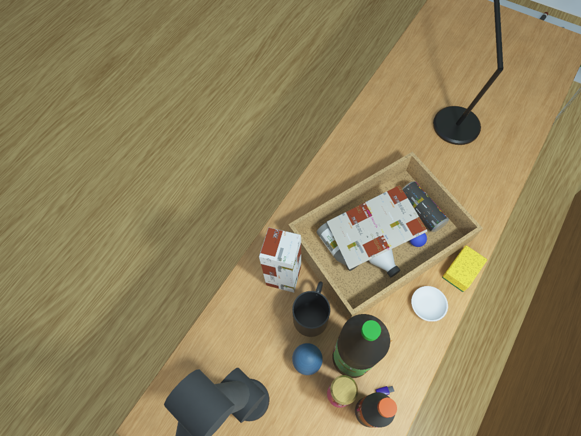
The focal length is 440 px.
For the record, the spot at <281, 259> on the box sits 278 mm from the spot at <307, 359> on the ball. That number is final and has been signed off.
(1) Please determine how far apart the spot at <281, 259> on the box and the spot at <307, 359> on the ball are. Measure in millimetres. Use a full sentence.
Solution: From the spot at <281, 259> on the box to the spot at <307, 359> on the ball it is 278 mm.
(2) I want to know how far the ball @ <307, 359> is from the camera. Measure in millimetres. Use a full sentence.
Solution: The camera sees the ball @ <307, 359> at a depth of 1132 mm.
